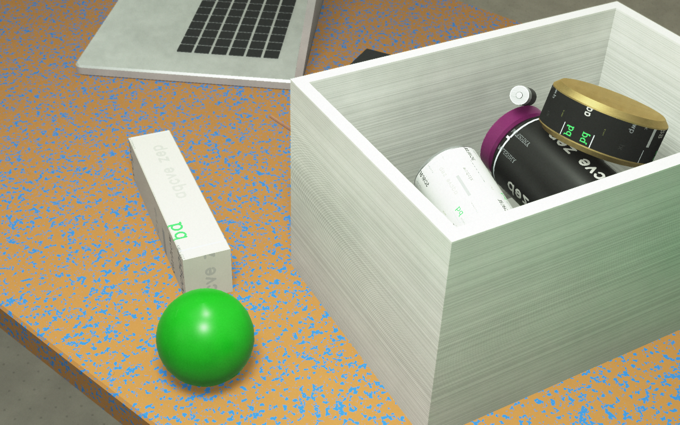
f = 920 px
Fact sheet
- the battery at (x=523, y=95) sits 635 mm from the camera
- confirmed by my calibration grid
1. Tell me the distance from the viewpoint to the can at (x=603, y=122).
The depth is 580 mm.
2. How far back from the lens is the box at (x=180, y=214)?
Depth: 680 mm.
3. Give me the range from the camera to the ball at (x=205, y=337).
It's 564 mm away.
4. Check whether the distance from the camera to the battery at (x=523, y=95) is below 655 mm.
yes
